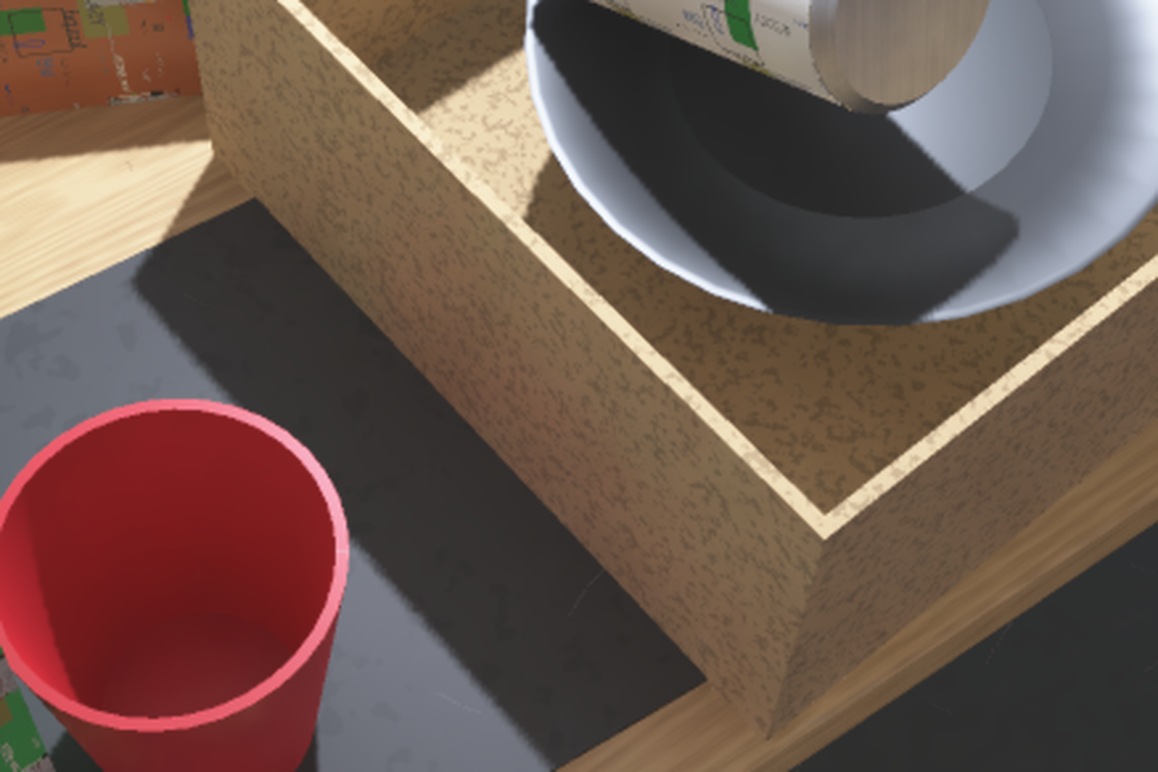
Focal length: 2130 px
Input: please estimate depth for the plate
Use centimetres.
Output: 61
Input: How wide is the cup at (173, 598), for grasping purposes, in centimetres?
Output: 8.6
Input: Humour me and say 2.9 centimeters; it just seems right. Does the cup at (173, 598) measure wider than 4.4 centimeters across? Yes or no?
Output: yes
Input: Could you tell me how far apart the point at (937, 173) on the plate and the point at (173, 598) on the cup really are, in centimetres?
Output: 24.7
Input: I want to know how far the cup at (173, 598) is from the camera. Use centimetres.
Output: 58.8
